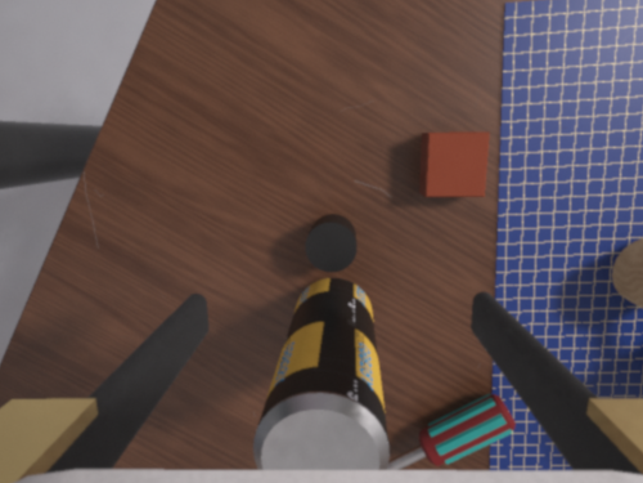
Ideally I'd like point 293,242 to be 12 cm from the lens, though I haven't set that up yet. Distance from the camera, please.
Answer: 27.1 cm
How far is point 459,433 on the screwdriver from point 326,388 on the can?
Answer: 16.9 cm
